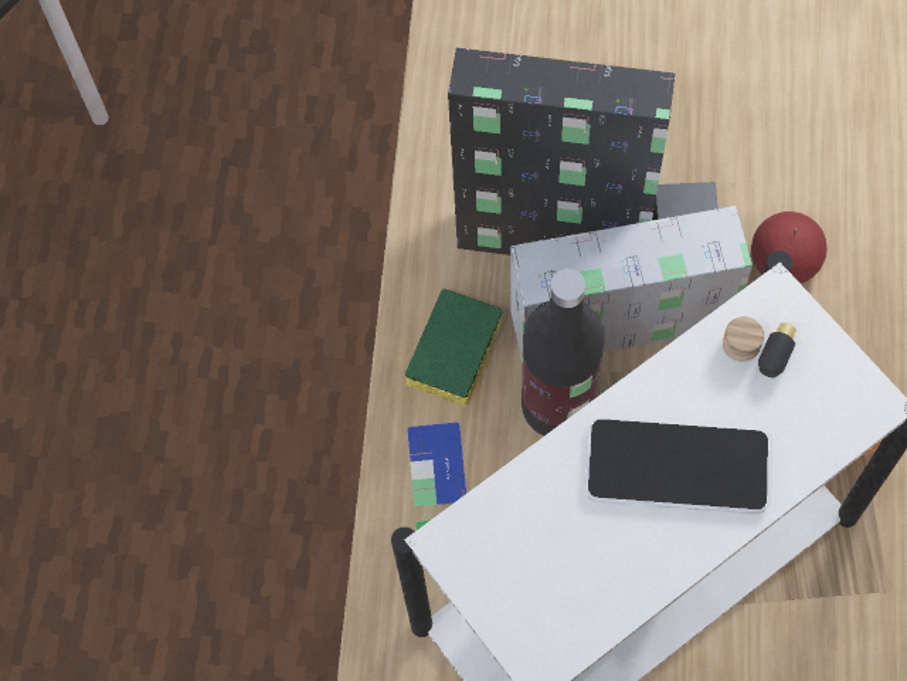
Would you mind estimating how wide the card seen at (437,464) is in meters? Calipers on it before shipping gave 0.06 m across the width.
0.06 m
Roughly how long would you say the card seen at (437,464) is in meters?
approximately 0.1 m
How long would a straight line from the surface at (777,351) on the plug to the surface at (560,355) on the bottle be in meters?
approximately 0.26 m
